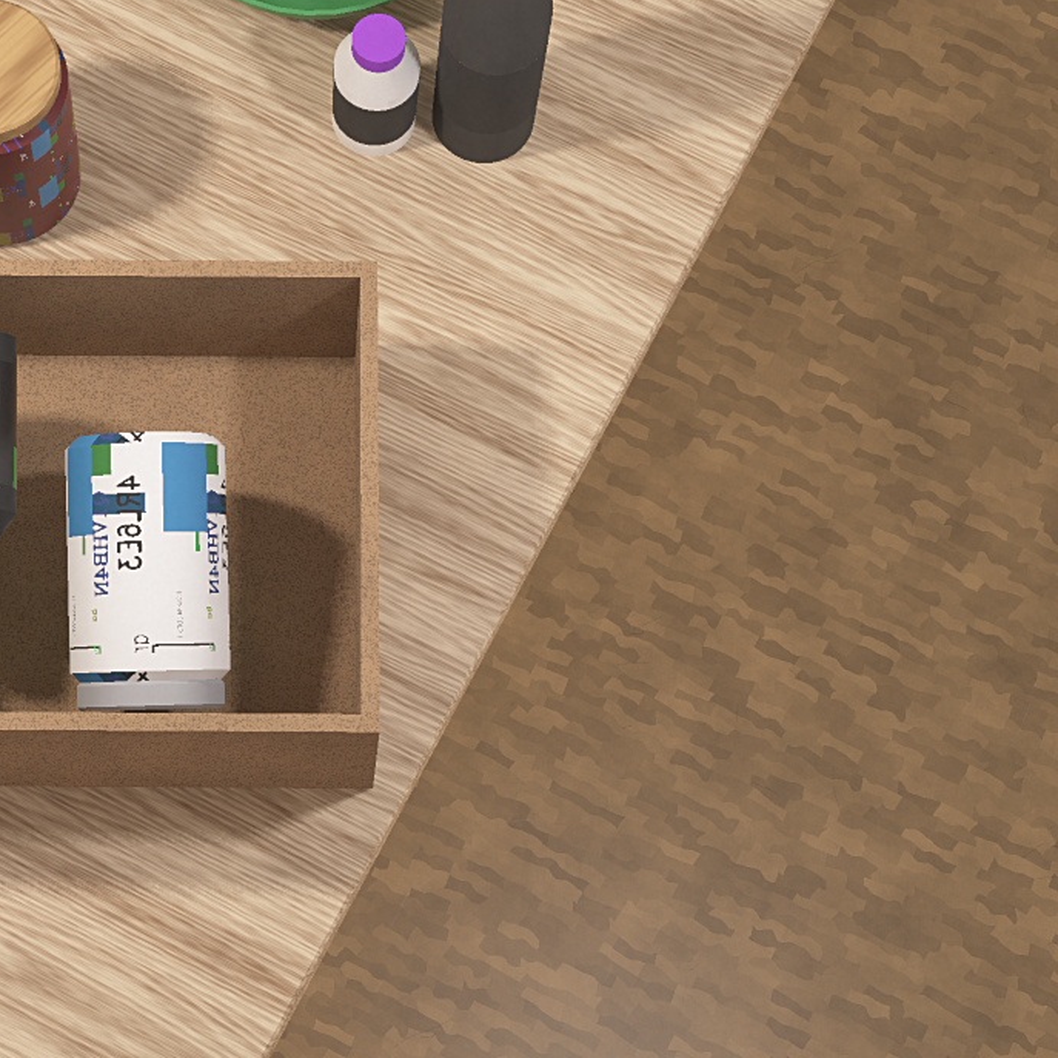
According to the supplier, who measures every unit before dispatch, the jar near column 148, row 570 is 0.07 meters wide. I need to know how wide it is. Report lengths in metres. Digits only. 0.07
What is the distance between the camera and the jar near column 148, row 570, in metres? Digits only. 1.41
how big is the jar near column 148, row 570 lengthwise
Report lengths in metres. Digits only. 0.12
